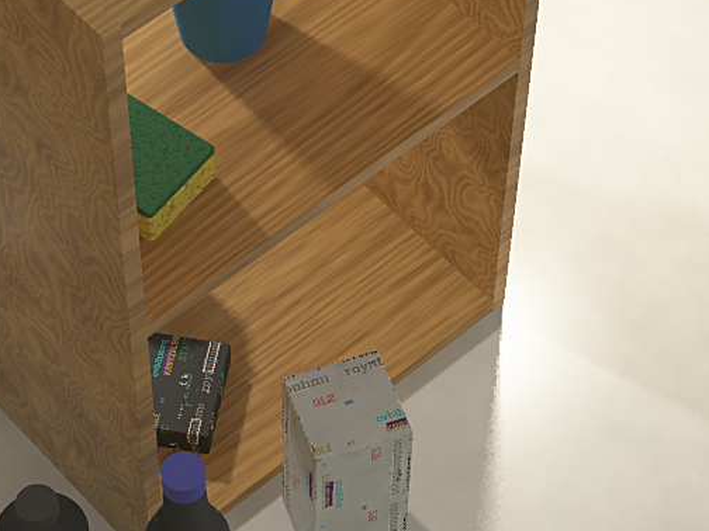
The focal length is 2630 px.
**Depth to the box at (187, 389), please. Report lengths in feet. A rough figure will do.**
The camera is 7 ft from the box at (187, 389).

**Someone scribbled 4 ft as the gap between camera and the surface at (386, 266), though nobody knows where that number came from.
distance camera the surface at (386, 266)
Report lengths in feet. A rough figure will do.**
Close to 7 ft.

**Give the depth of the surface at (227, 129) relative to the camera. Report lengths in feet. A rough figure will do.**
The surface at (227, 129) sits about 6 ft away.

